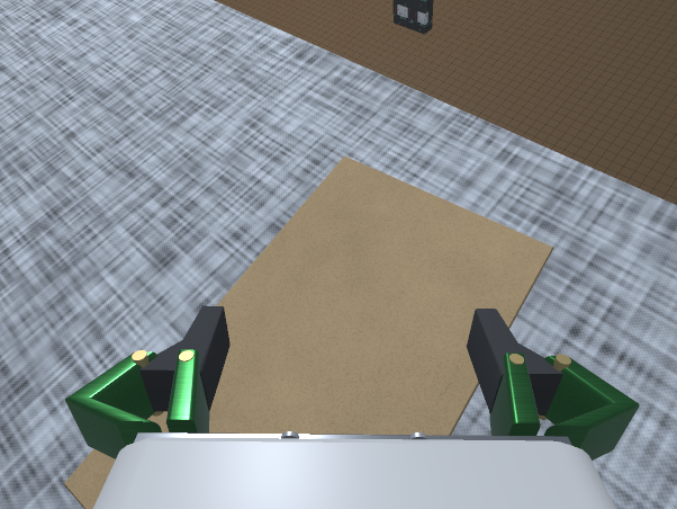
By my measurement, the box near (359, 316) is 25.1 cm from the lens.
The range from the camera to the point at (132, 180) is 44.9 cm.
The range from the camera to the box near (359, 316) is 25.1 cm.
